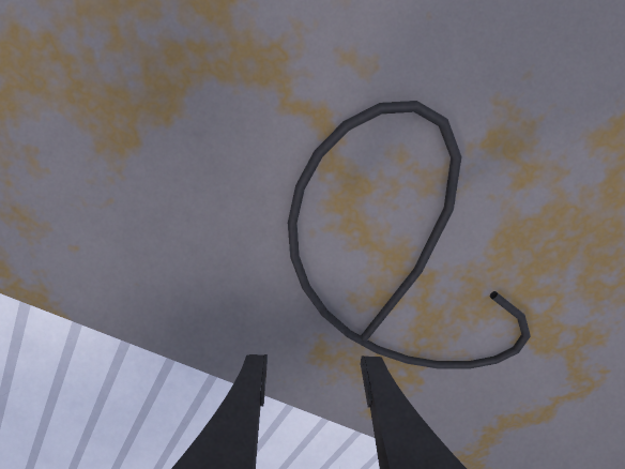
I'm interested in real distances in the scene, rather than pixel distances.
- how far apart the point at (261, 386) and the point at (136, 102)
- approx. 11.5 centimetres
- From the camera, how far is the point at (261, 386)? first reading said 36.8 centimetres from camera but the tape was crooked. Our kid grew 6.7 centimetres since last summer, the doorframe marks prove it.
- approx. 13.2 centimetres
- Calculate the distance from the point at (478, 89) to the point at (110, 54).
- approx. 13.9 centimetres
